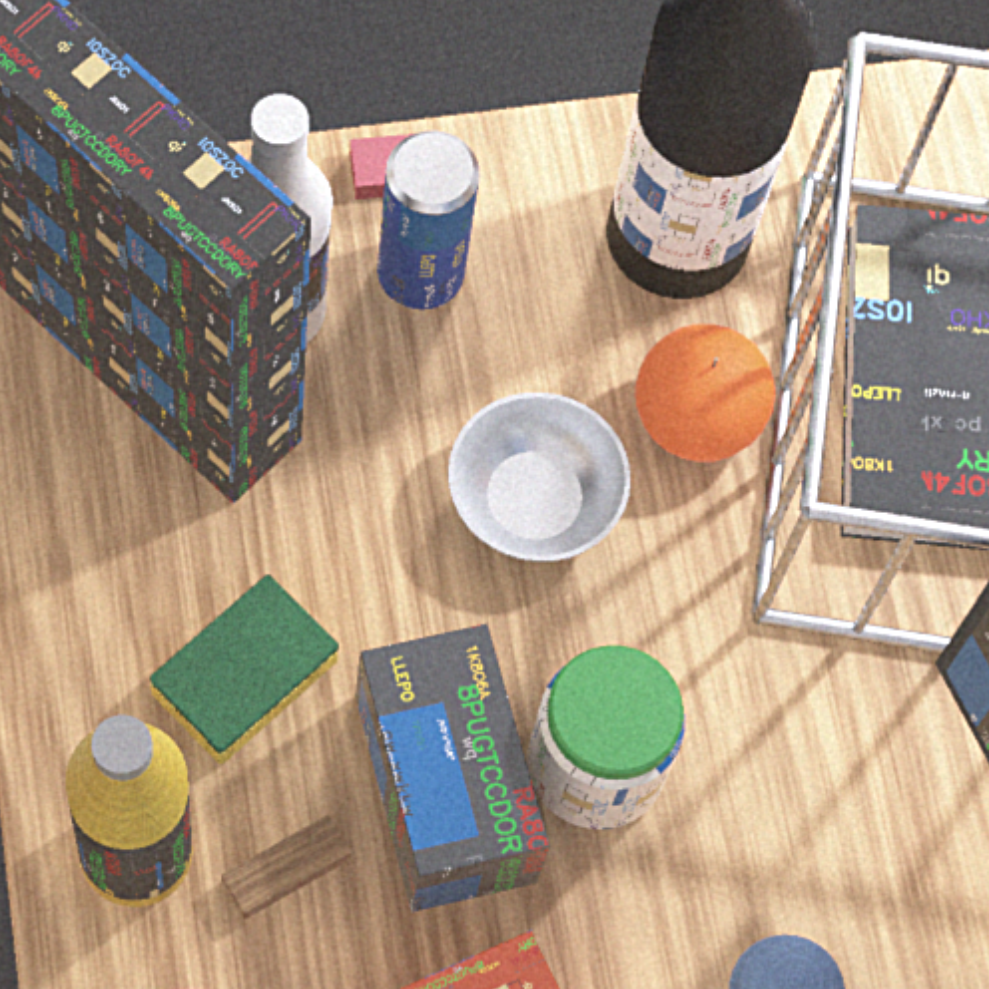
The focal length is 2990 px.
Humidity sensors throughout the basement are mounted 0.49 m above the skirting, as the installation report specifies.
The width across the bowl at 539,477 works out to 0.1 m.
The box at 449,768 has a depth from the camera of 1.6 m.
